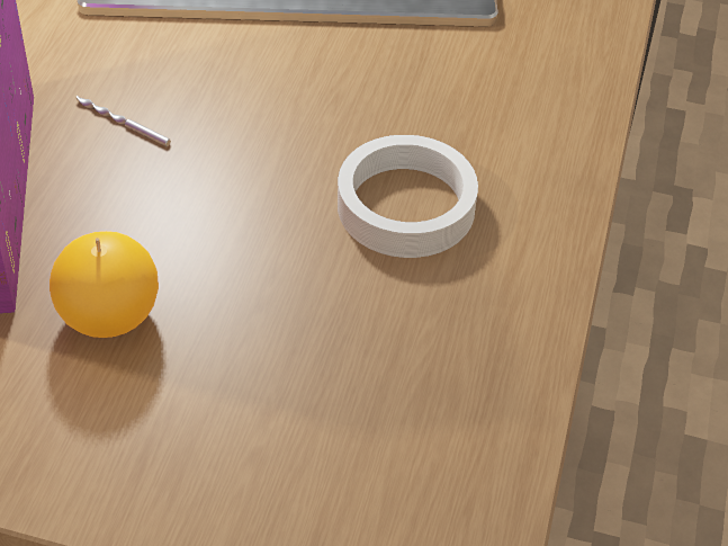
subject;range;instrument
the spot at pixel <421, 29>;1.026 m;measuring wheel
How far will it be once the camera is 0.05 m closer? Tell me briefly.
That would be 0.976 m.
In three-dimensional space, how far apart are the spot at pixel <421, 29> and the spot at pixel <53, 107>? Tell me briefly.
I get 0.284 m.
